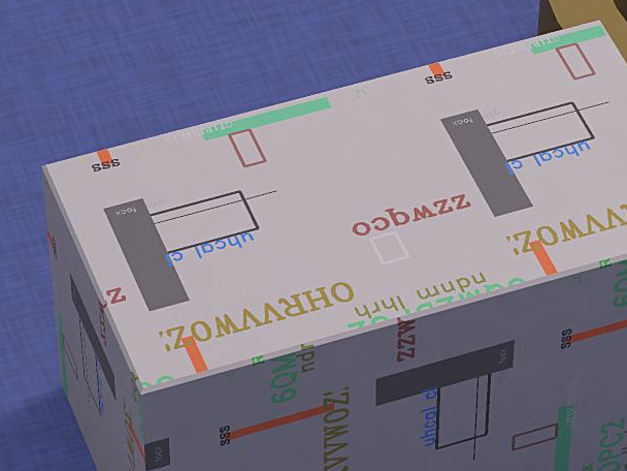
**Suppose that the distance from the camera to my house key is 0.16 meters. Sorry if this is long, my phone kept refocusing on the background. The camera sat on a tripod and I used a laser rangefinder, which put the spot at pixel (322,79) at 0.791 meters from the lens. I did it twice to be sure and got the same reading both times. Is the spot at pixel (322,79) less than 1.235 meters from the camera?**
Yes

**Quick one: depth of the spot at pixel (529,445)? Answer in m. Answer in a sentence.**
In camera coordinates, the spot at pixel (529,445) has a depth of 0.689 meters.

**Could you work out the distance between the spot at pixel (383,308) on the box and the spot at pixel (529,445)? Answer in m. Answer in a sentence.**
The segment joining the spot at pixel (383,308) on the box and the spot at pixel (529,445) has a length of 0.06 meters.

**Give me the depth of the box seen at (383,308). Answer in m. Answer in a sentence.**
In camera coordinates, the box seen at (383,308) has a depth of 0.646 meters.

